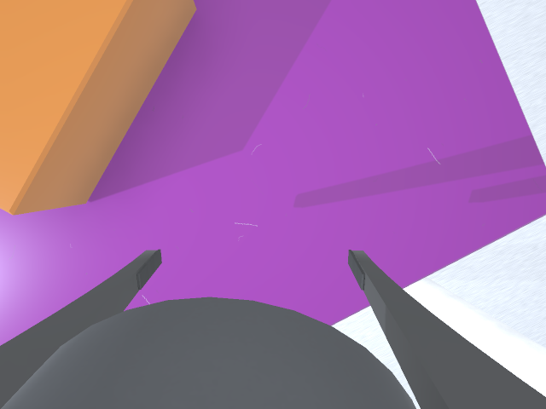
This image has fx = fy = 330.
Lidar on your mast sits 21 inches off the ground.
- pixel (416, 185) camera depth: 8 inches.
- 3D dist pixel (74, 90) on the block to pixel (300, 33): 5 inches.
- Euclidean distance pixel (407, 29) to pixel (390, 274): 6 inches.
